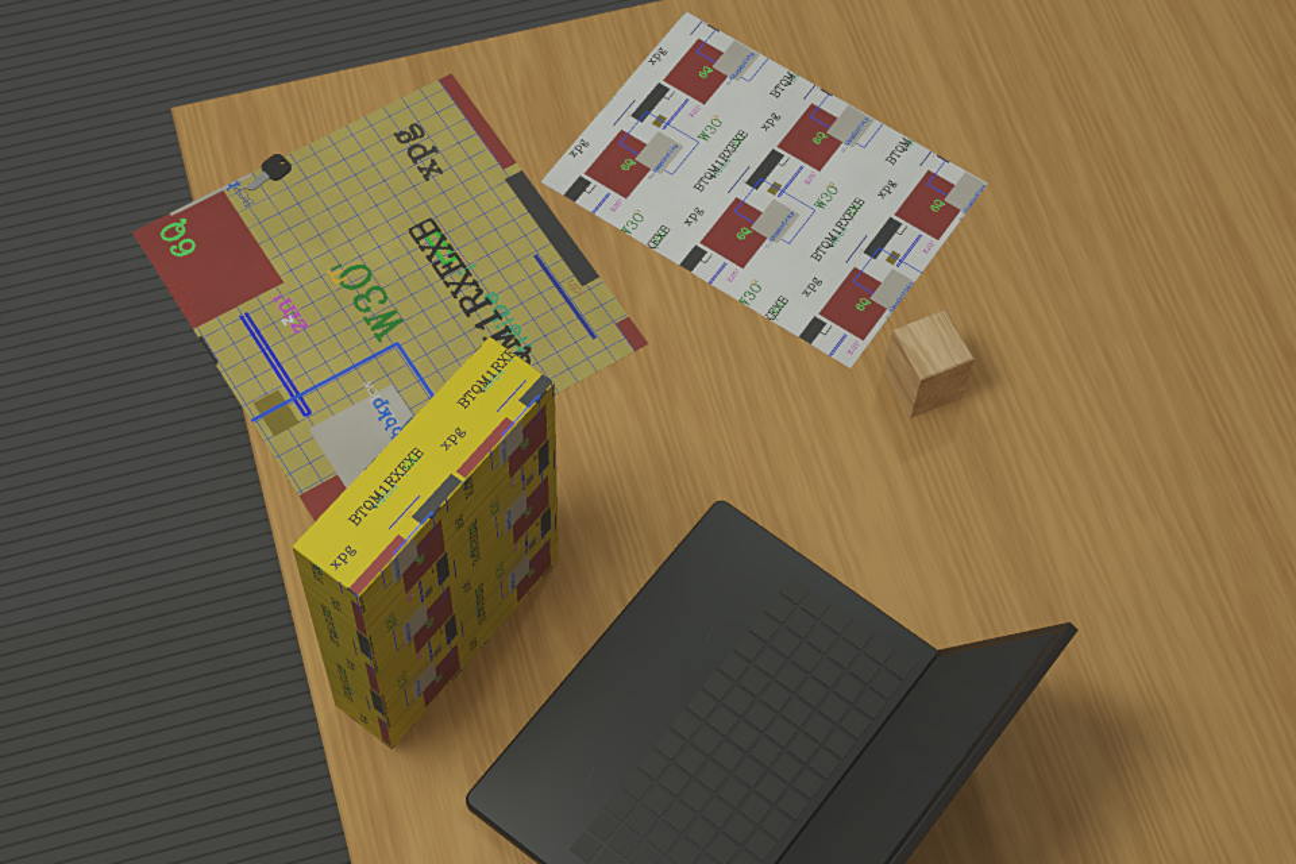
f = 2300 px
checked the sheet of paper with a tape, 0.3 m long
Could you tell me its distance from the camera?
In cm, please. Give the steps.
Actual size = 30.0 cm, as given
Edge pixels: (616, 93), (918, 275)
Size in the image = √((918 - 616)² + (275 - 93)²) = 353 px
Distance from the camera = focal length × actual size / size in the image = 2300 × 30.0 / 353 = 195.5 cm
